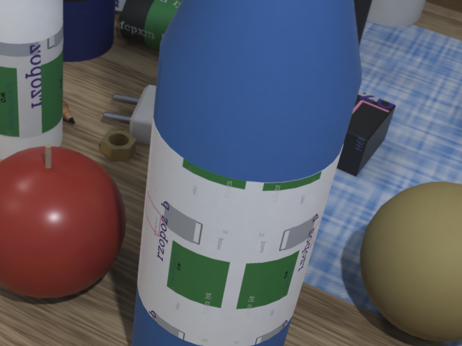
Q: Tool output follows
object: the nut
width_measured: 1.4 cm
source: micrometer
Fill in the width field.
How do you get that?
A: Real span = 1.4 cm (as stated)
No estimate is needed, so the answer is 1.4 cm.
